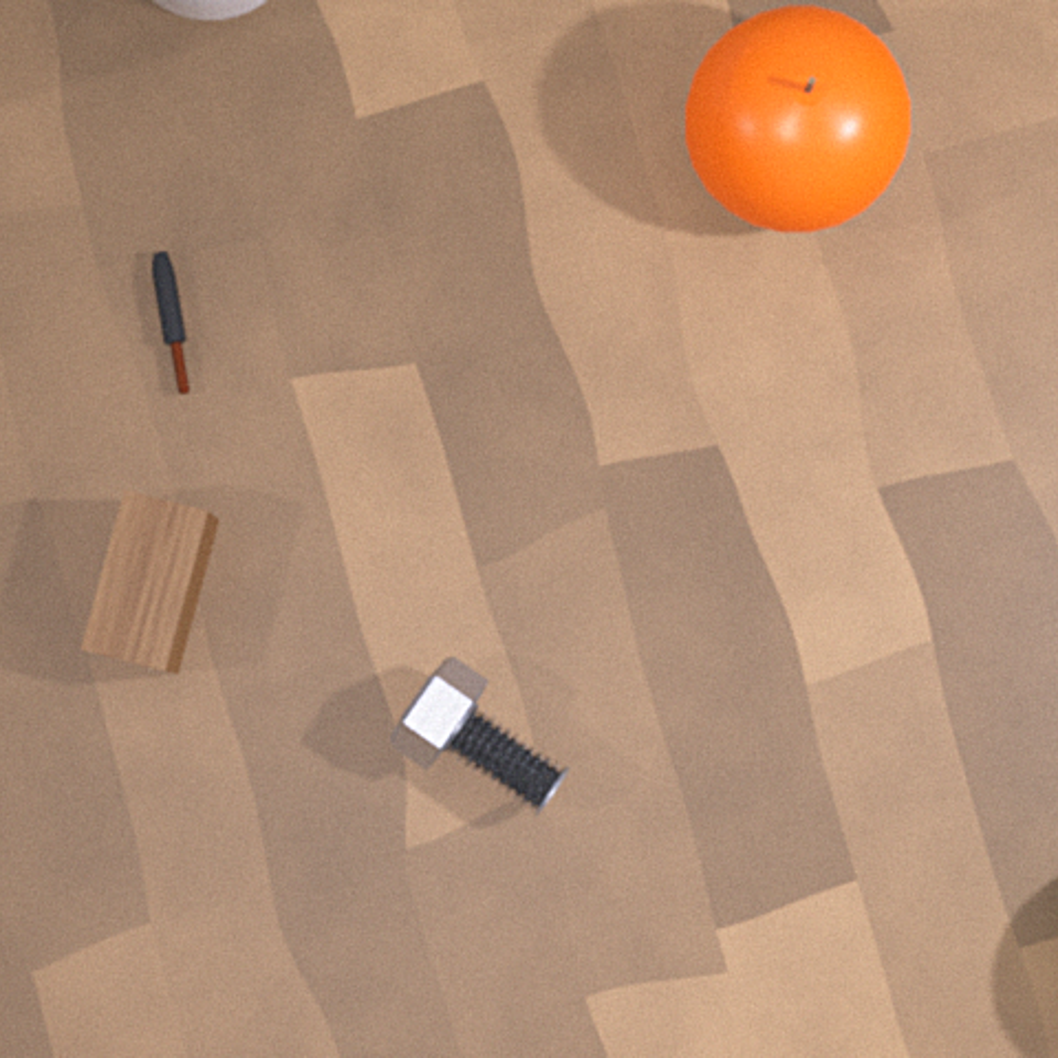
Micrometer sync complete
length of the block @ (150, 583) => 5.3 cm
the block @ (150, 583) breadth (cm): 3.2
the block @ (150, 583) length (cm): 5.3
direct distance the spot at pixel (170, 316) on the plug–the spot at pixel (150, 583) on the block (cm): 9.4
